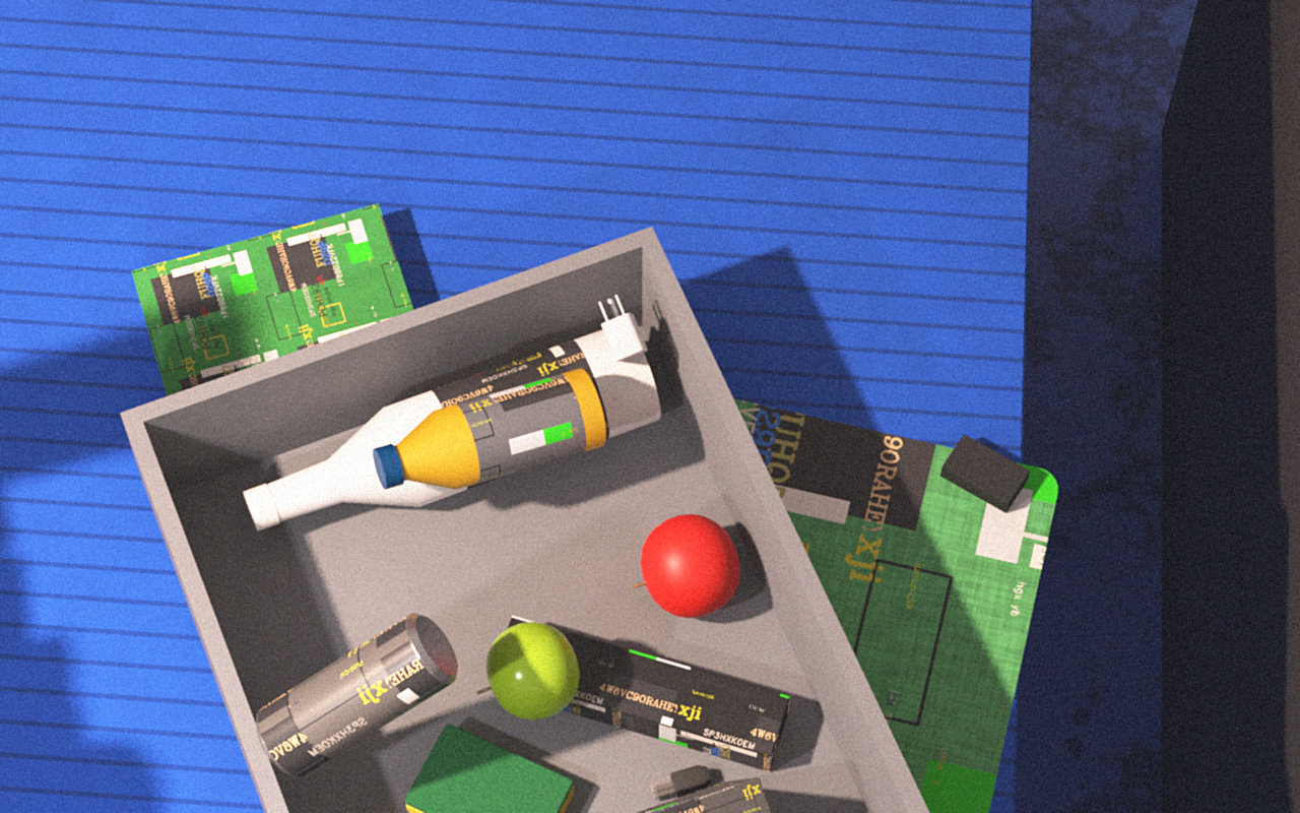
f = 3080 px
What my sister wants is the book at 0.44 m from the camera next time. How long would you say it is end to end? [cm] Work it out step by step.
Depth ~ 229.2 cm
Opposite edges: (149, 333), (398, 262)
Size in the image = sqrt((398 - 149)**2 + (333 - 262)**2) = 259 px
Actual size = depth * size in the image / focal length = 229.2 * 259 / 3080 = 19.3 cm
